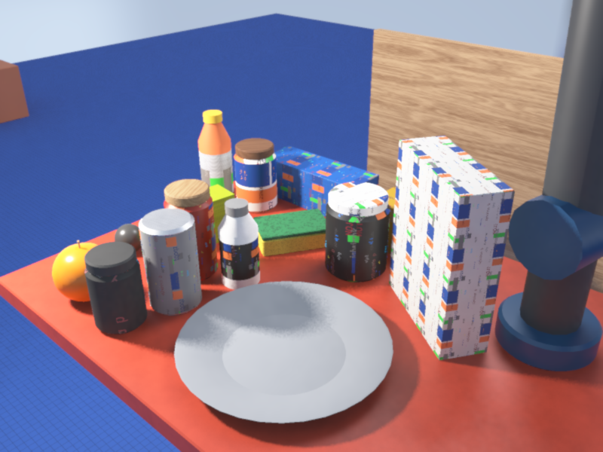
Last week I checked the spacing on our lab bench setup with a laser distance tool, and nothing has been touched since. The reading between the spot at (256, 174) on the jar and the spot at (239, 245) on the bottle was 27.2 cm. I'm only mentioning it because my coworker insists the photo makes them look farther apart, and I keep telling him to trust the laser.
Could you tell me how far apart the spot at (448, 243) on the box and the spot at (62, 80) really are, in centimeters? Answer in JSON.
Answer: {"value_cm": 552.2}
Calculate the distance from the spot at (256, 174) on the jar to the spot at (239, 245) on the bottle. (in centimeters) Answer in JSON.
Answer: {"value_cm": 27.2}
